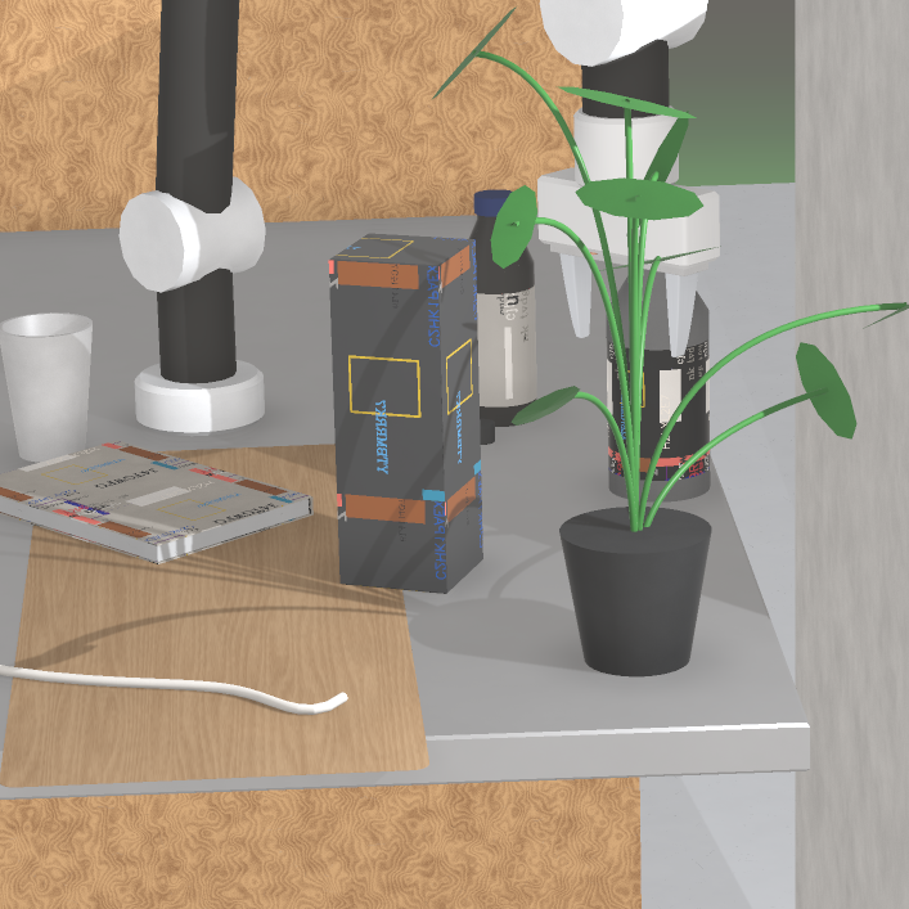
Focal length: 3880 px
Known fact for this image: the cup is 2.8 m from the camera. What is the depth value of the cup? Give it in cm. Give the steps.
Depth ≈ 280.0 cm (as stated)
So the depth is 280.0 cm.
